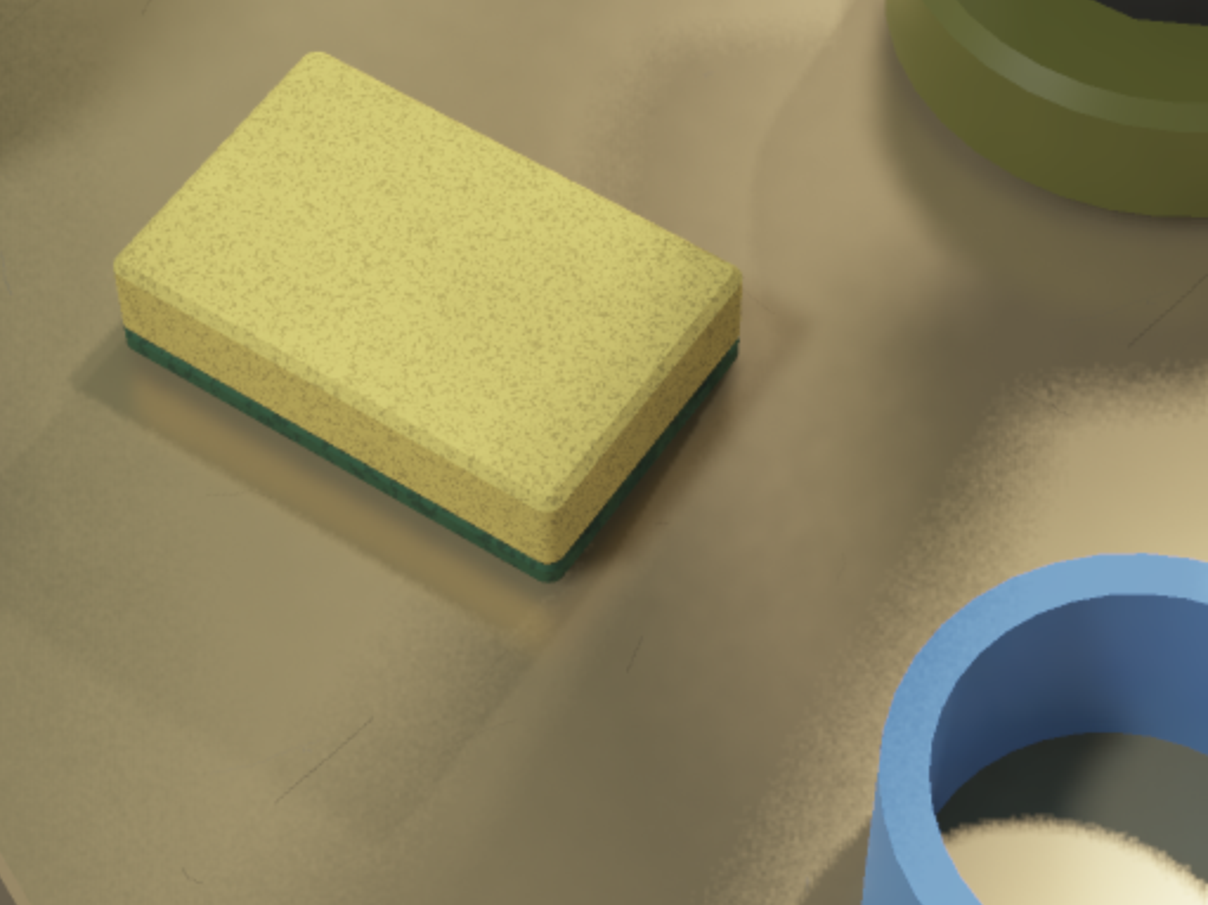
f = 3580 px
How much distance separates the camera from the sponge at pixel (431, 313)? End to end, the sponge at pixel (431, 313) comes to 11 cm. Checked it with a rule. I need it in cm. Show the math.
Actual size ≈ 11.0 cm (from the question)
Edge pixels: (196, 173), (667, 441)
Size in pixels = √((667 − 196)² + (441 − 173)²) = 542 px
Depth = focal length × actual size ÷ size in pixels = 3580 × 11.0 ÷ 542 = 72.7 cm
